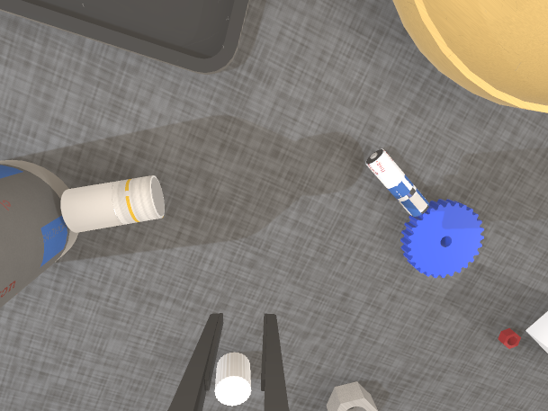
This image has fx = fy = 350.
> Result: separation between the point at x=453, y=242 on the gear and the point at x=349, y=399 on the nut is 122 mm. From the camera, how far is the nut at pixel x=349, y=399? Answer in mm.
230 mm.
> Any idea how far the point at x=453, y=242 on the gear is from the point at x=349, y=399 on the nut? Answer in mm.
122 mm.
